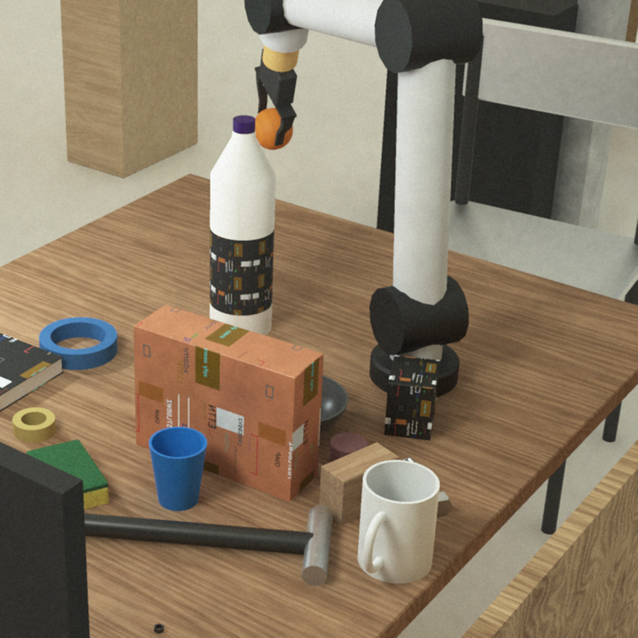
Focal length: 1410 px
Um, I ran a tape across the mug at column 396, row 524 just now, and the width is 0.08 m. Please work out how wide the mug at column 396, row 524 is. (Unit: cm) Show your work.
True size: about 8.0 cm (given)
No estimate is needed, so the answer is 8.0 cm.
